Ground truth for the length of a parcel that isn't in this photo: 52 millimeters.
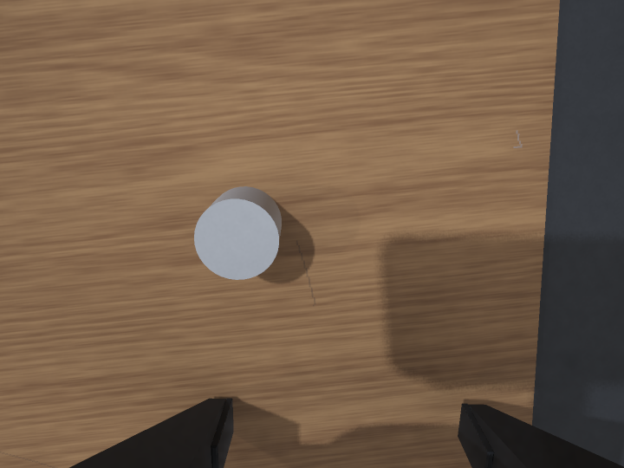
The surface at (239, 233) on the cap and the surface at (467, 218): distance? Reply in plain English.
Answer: ~59 millimeters
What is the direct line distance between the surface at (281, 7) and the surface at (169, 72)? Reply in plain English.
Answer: Somewhere around 29 millimeters.
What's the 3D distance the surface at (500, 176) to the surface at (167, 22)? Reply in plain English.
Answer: Just about 87 millimeters.
